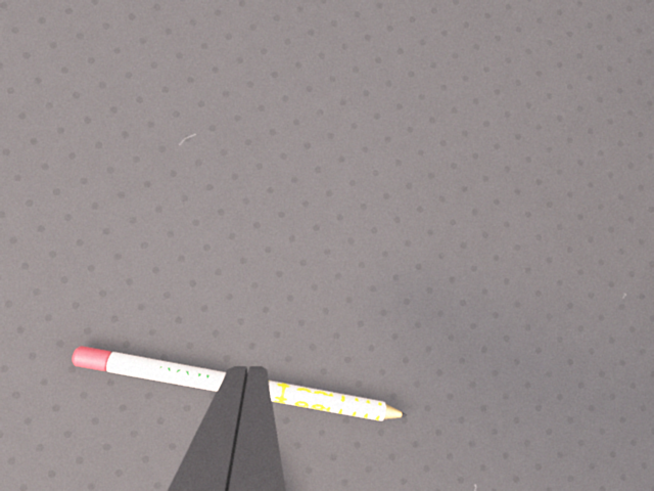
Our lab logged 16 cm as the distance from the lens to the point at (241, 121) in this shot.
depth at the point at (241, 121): 16 cm.
